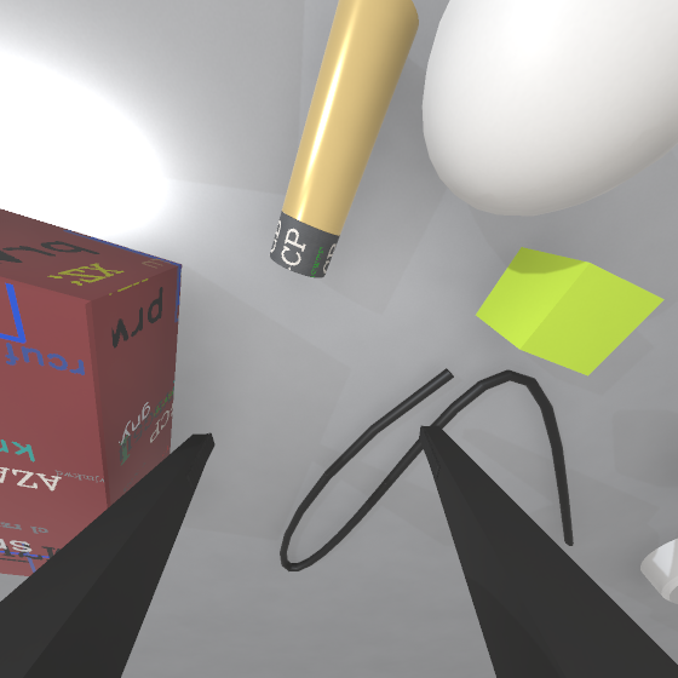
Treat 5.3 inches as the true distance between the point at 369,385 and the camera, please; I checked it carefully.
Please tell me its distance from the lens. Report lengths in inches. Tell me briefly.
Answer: Measured from the camera, the point at 369,385 is 5.3 inches away.
